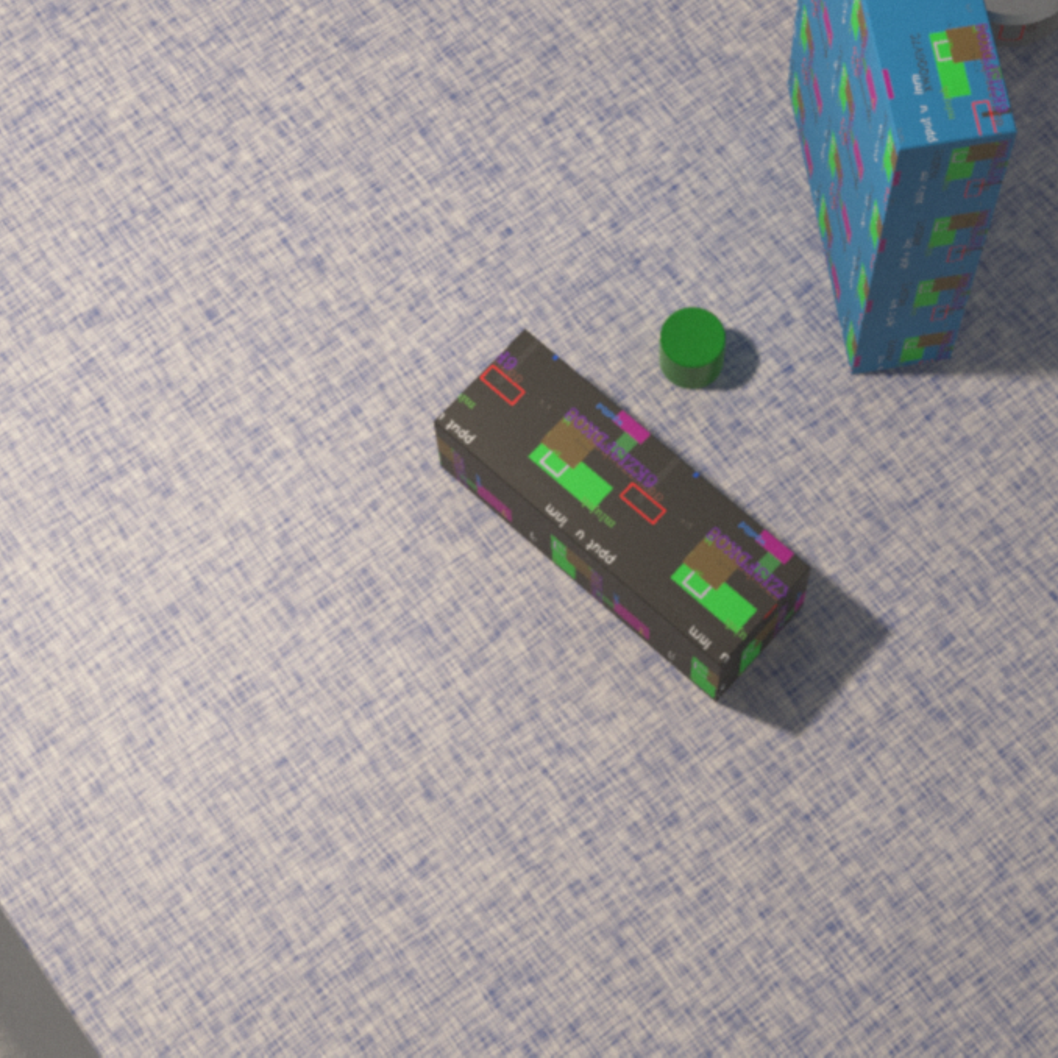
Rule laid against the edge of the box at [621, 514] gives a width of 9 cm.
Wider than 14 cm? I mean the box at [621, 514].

no

